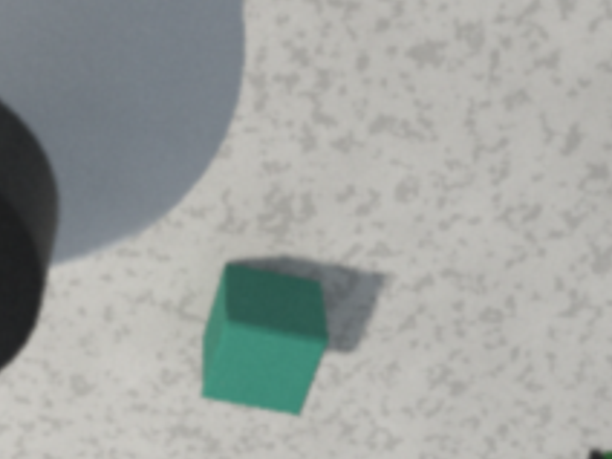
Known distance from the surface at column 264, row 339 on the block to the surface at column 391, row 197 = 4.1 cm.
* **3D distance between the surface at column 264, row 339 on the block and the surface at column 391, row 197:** 4.1 cm
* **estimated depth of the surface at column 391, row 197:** 25.2 cm
